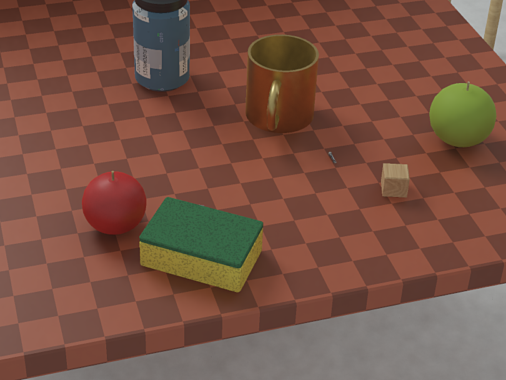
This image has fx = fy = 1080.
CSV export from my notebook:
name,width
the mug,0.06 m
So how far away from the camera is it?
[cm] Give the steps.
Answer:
True size = 6.0 cm (from the question)
Edges: (247, 82), (315, 85)
Size in the image = sqrt((315 - 247)^2 + (85 - 82)^2) = 68 px
Depth = focal length * true size / size in the image = 1080 * 6.0 / 68 = 95.3 cm
